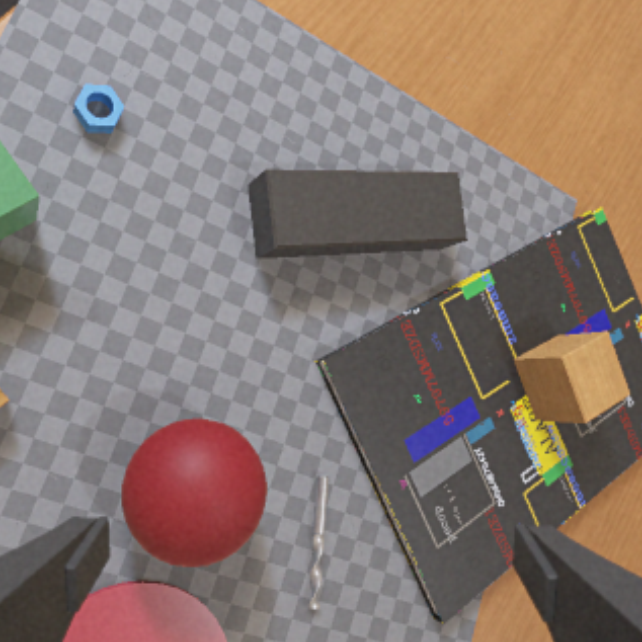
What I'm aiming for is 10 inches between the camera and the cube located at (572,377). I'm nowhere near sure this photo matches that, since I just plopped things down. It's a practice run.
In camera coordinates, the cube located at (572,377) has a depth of 14 inches.
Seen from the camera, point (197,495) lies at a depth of 10 inches.
